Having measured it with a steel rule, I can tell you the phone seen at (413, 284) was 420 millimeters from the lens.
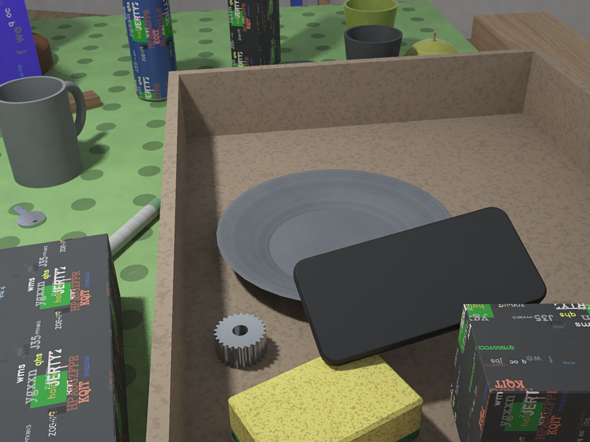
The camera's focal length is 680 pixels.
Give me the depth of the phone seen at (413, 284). 420 millimeters
